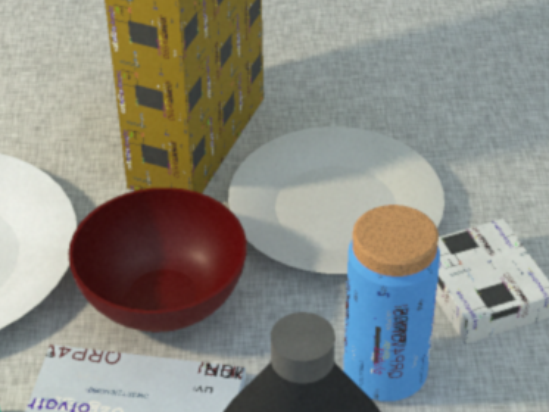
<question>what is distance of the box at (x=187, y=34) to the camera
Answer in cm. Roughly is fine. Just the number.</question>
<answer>102</answer>
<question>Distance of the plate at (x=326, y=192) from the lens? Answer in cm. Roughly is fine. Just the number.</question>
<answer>114</answer>
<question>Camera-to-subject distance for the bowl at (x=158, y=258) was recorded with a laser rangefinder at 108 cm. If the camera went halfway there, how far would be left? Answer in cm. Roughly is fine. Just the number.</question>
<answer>54</answer>
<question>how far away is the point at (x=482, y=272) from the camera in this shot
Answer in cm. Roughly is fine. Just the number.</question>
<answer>104</answer>
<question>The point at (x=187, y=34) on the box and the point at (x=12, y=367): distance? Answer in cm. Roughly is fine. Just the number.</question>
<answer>28</answer>
